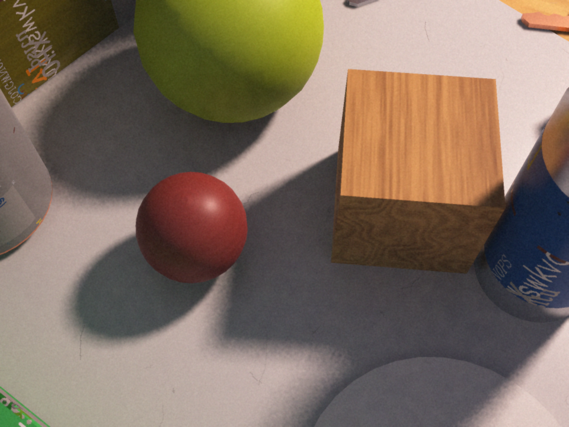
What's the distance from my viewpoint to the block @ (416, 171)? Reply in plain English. The depth is 21.6 cm.
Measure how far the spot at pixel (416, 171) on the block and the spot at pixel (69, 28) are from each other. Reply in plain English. That's roughly 16.8 cm.
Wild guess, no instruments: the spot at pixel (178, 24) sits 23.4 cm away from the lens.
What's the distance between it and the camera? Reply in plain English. That's 23.5 cm.
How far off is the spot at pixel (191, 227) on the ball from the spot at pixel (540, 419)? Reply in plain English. Around 13.3 cm, point to point.
